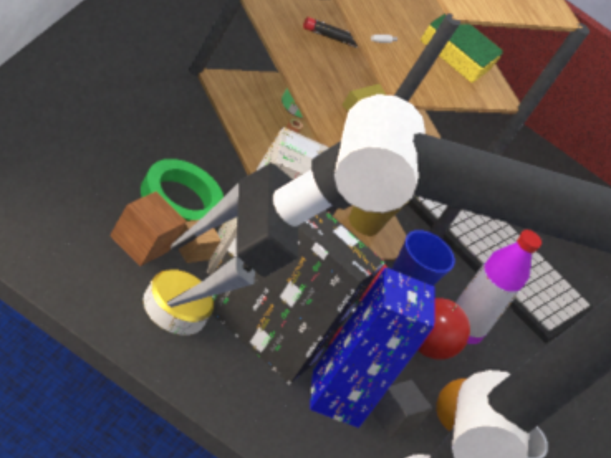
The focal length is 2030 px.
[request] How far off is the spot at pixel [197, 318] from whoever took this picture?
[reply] It's 252 cm away.
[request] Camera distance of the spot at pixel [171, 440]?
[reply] It's about 350 cm away.
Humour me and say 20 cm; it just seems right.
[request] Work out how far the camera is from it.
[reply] Maybe 350 cm.
